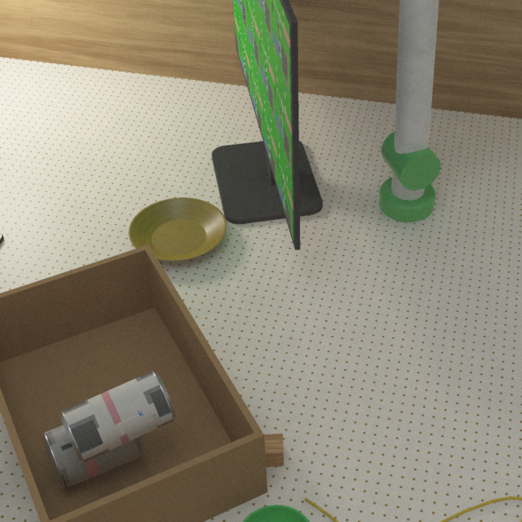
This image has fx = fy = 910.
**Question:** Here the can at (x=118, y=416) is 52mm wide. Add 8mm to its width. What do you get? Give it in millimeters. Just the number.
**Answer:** 60

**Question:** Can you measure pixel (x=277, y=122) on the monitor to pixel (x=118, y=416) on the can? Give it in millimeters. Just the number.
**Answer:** 396

